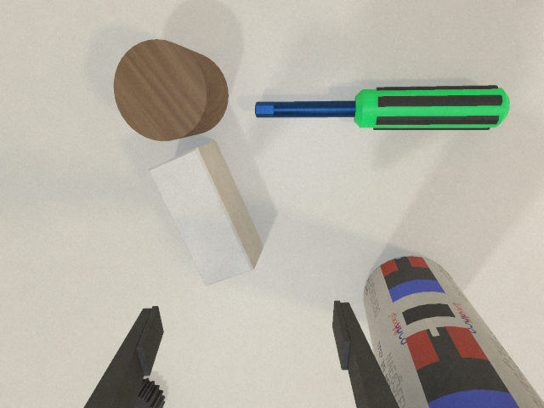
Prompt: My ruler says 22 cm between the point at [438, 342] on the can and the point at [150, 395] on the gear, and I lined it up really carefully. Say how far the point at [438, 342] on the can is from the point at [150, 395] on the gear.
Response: 22 cm

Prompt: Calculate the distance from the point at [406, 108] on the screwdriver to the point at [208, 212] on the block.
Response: ~12 cm

